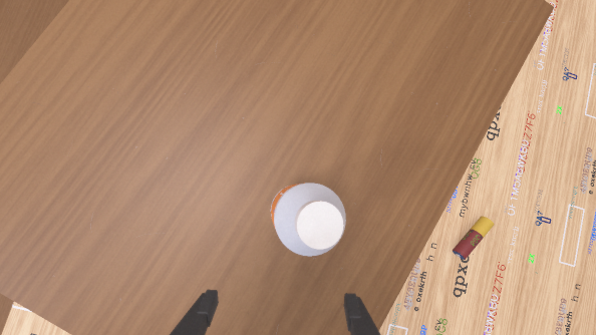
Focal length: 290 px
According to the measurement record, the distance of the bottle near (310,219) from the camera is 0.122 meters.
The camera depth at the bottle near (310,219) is 0.122 meters.
